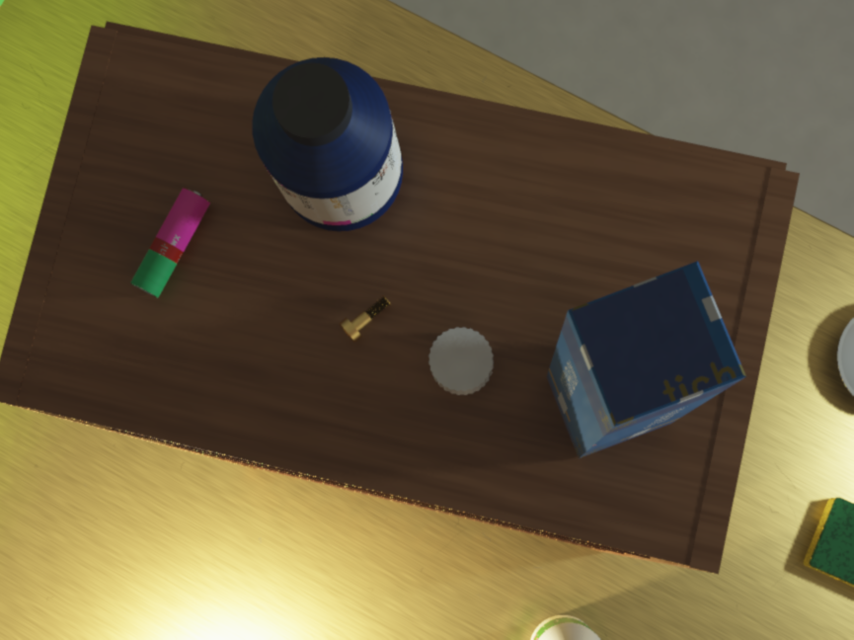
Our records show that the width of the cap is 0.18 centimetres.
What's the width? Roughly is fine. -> I think there's been a mix-up: it looks like 3 centimetres, not 0.18 centimetres.
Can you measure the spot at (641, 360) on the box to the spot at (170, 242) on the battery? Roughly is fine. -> 28 centimetres.
